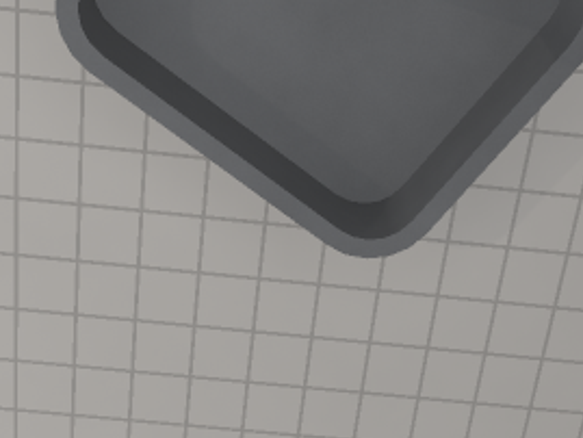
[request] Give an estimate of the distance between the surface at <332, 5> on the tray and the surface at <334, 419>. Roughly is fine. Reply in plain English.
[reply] The segment joining the surface at <332, 5> on the tray and the surface at <334, 419> has a length of 16 centimeters.
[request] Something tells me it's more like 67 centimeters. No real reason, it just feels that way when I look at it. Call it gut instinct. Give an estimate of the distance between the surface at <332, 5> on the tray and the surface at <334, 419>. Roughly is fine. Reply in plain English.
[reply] The Euclidean distance from the surface at <332, 5> on the tray to the surface at <334, 419> measures 16 centimeters.
